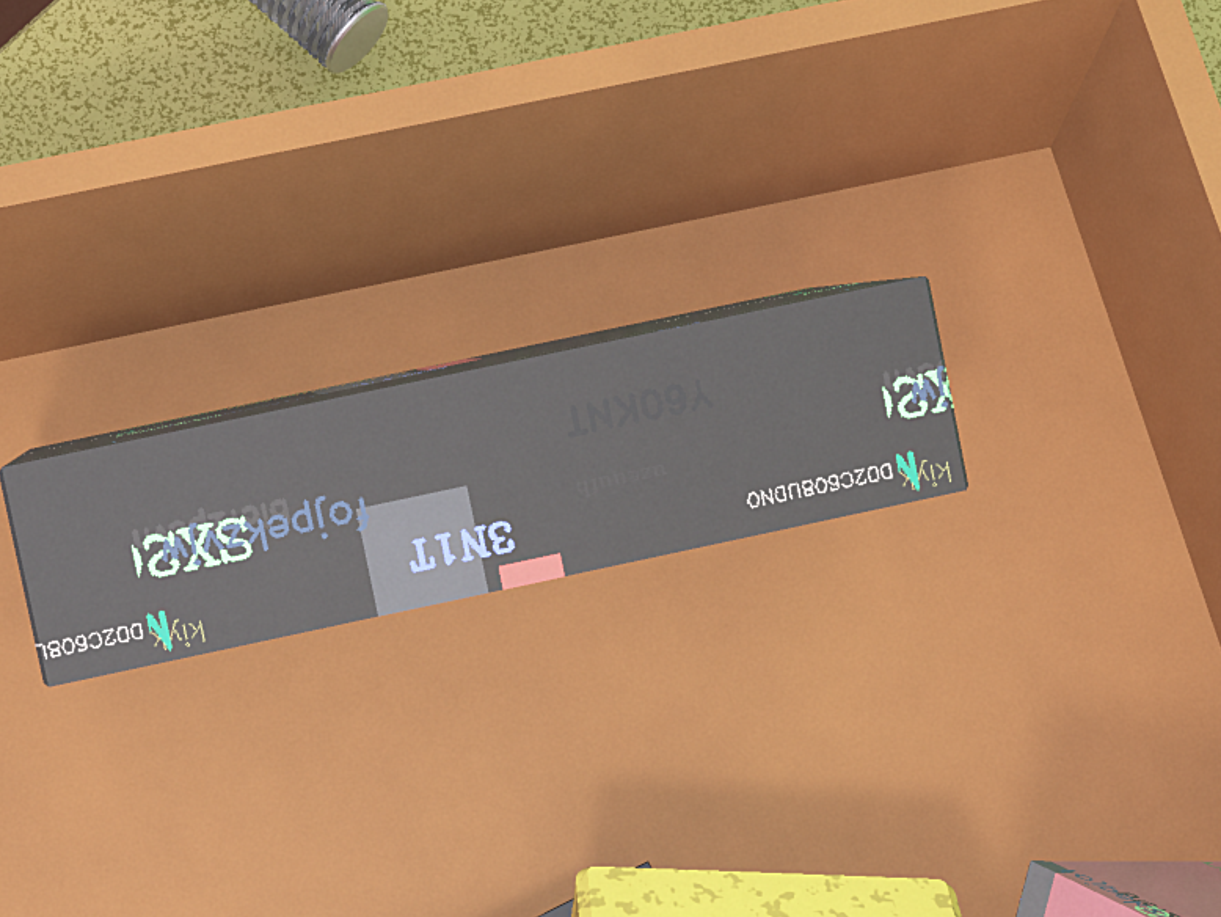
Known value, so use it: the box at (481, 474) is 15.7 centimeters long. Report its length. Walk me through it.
Real size ≈ 15.7 cm (your figure)
So the length is 15.7 cm.
